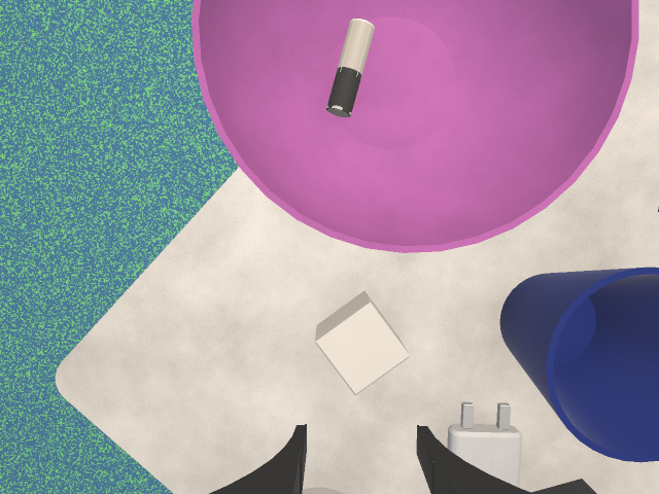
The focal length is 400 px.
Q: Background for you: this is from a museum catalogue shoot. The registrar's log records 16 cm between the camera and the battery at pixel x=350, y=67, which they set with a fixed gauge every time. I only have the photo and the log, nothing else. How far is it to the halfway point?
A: 8 cm.
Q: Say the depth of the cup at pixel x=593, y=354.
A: 17.4 cm.
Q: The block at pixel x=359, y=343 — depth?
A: 15.5 cm.
